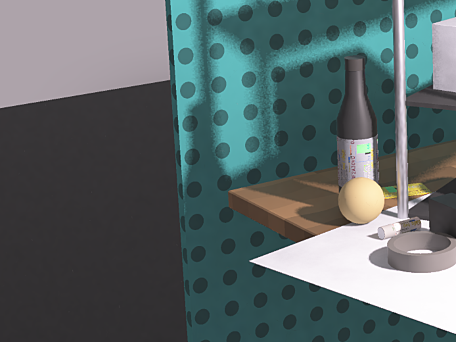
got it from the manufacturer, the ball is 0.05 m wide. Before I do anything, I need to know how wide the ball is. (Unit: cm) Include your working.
Actual size ≈ 5.0 cm (from the question)
No estimate is needed, so the answer is 5.0 cm.
